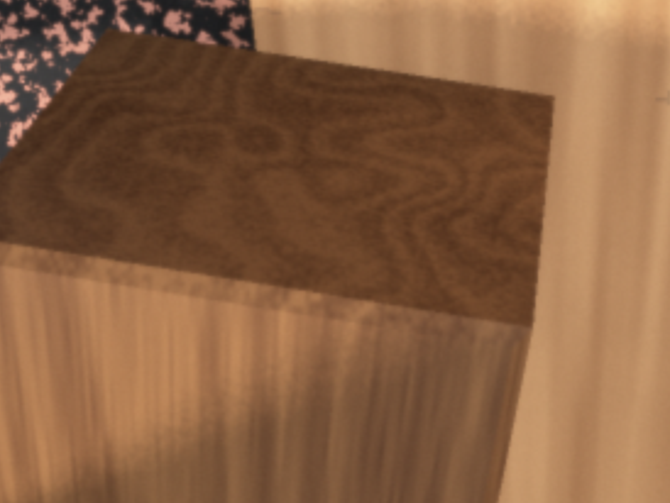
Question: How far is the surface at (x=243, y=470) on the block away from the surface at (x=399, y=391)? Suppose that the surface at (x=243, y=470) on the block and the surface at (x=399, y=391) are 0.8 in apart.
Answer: 0.8 in

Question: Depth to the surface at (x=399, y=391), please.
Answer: Approximately 4.8 in

